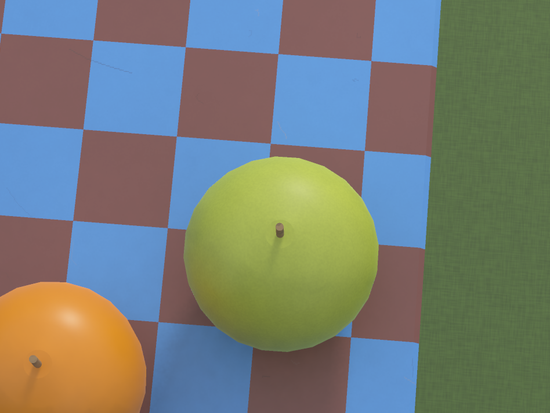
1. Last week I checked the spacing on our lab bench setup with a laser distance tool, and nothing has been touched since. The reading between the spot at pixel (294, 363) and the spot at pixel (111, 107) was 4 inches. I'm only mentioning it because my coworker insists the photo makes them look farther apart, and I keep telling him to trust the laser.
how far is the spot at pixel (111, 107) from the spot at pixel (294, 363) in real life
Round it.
4 inches
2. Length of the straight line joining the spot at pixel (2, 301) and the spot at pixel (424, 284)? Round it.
34 inches
